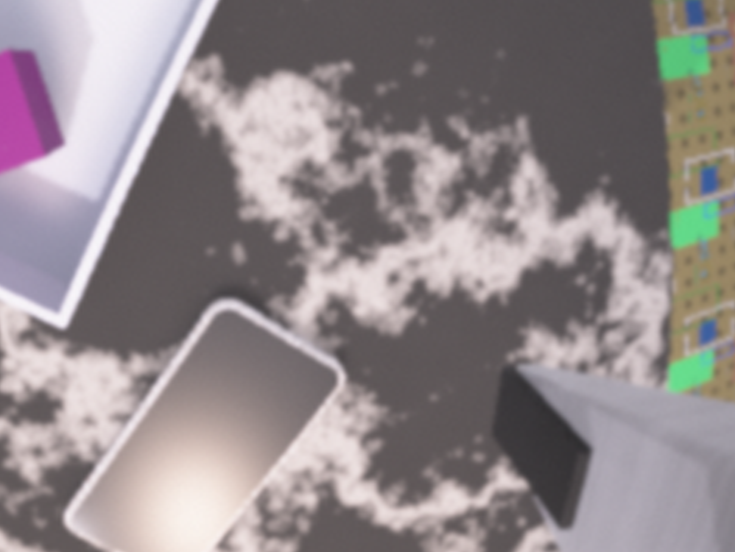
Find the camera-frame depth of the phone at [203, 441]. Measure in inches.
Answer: 13
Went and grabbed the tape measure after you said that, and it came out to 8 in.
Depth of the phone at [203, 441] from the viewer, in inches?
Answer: 8
